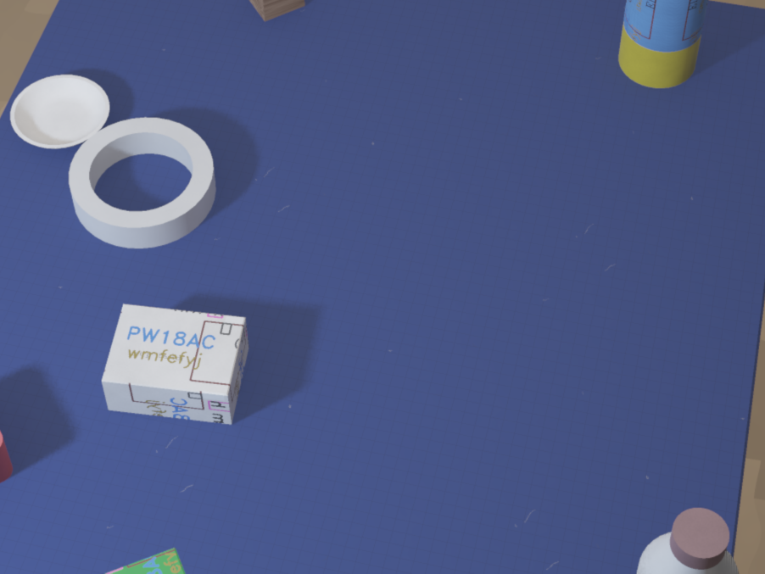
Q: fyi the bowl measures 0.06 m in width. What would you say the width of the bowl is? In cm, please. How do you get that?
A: Real span = 6.0 cm (given)
So the width is 6.0 cm.
